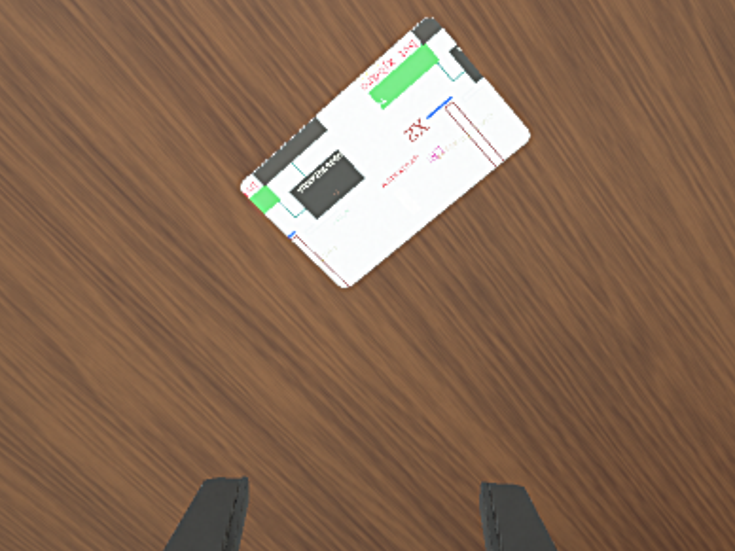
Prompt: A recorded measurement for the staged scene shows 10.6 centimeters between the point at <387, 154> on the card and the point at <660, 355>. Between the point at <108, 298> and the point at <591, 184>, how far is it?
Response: 13.9 centimeters

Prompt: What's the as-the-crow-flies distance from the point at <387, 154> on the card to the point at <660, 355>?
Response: 10.6 centimeters

